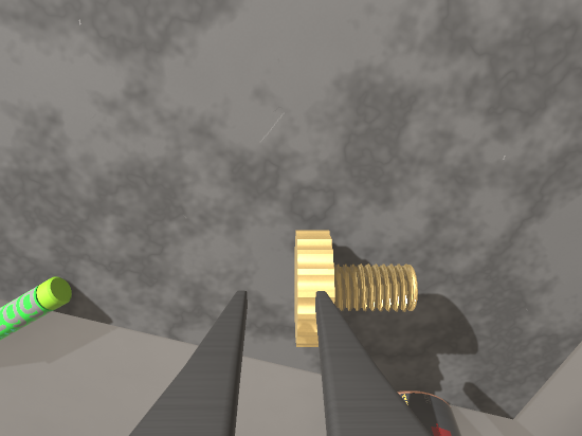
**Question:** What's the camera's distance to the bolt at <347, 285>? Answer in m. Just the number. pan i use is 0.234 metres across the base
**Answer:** 0.187

